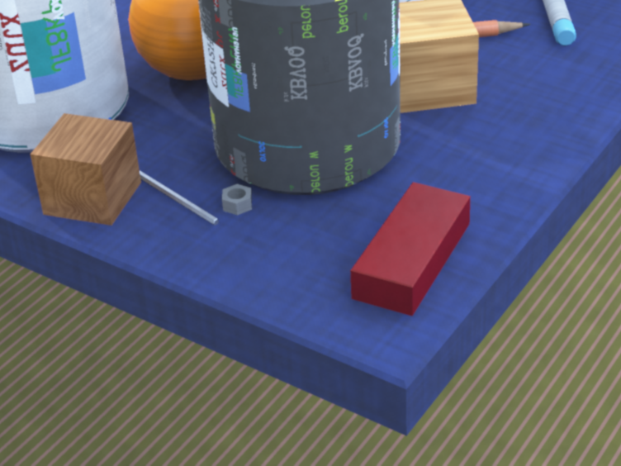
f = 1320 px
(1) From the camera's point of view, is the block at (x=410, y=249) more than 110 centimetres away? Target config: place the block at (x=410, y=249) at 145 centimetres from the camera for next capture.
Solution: No
